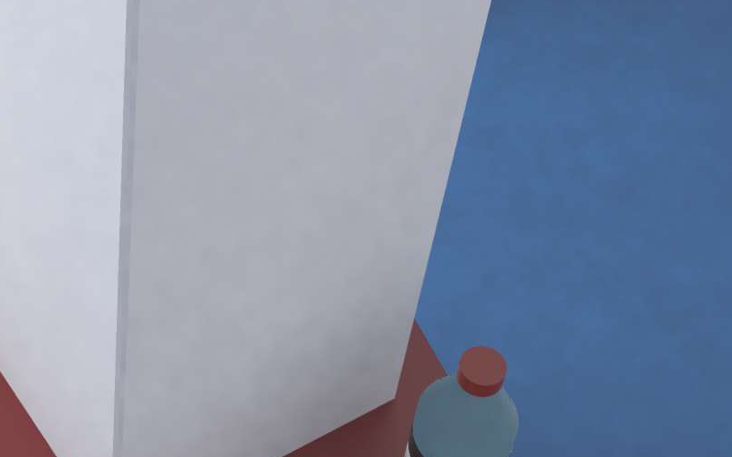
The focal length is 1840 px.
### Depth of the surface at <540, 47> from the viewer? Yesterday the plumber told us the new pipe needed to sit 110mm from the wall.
Approximately 2862mm

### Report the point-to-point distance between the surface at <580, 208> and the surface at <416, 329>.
Approximately 1296mm

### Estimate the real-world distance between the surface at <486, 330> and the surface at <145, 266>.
Approximately 1509mm

